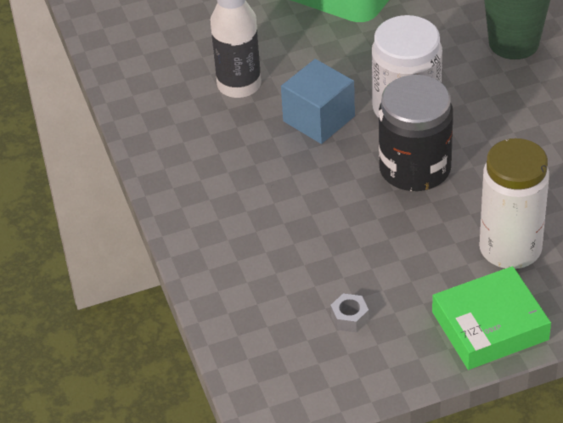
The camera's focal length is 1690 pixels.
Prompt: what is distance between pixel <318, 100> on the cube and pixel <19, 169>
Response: Approximately 1.44 m.

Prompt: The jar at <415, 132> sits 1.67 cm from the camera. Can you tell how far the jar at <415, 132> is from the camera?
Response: 1.67 cm can't be right. It looks like about 1.67 m.

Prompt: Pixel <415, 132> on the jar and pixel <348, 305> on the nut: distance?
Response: Approximately 0.19 m.

